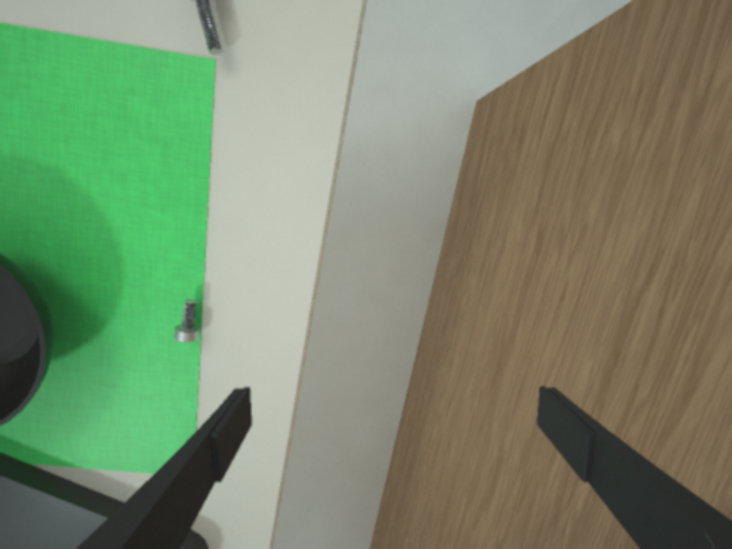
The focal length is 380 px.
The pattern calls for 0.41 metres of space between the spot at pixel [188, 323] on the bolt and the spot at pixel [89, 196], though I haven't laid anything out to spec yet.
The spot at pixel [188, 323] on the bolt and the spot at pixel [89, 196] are 0.101 metres apart.
